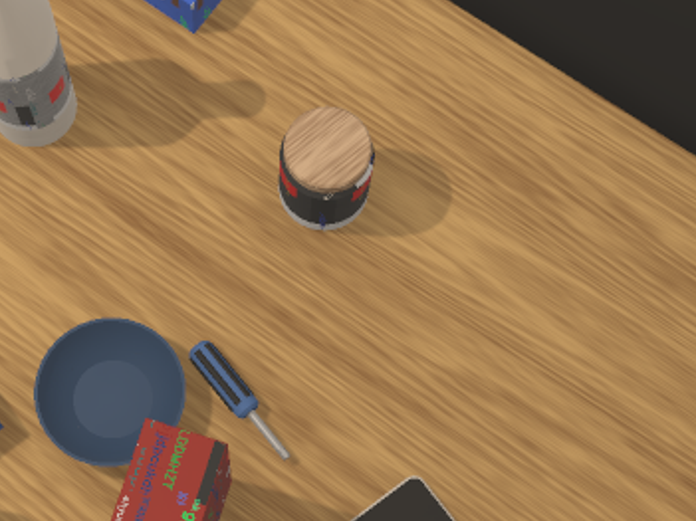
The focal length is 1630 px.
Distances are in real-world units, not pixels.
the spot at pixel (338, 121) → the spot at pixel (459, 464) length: 0.3 metres.
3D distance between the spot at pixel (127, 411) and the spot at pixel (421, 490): 0.25 metres.
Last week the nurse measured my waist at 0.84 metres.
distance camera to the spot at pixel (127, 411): 1.35 metres.
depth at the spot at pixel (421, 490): 1.34 metres.
